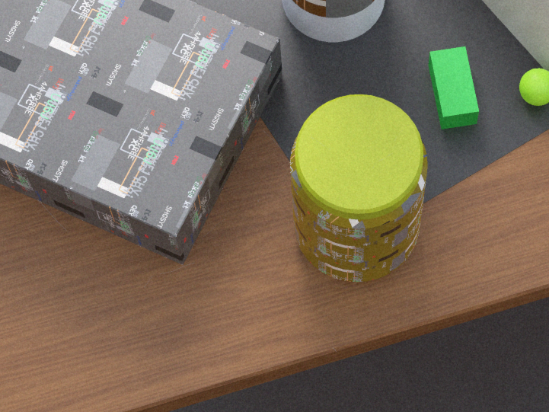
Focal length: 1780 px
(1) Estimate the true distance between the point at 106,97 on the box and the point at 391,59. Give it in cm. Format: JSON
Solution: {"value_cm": 21.3}
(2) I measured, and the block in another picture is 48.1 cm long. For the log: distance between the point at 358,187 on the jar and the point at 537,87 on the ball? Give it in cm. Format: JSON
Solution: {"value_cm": 20.6}
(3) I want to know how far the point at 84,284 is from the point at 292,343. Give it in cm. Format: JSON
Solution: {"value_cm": 15}
